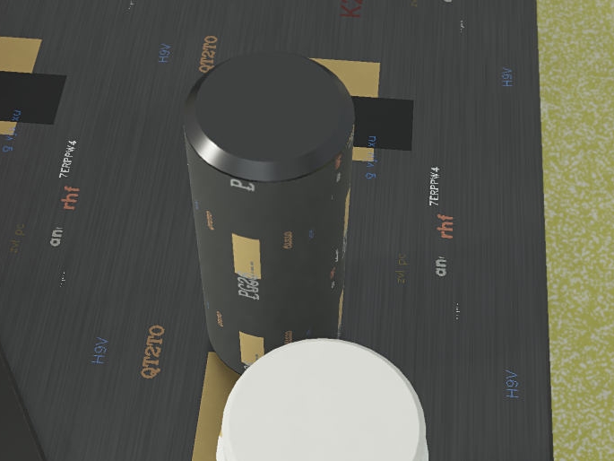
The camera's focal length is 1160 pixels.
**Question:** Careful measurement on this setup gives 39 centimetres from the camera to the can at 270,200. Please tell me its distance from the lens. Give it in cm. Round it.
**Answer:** You said it's 39 centimetres.

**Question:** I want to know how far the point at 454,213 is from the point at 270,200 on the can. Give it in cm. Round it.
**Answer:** 18 centimetres

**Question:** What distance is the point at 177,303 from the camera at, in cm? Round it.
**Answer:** Depth: 52 centimetres.

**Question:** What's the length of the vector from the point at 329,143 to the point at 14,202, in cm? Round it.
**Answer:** Straight line: 22 centimetres.

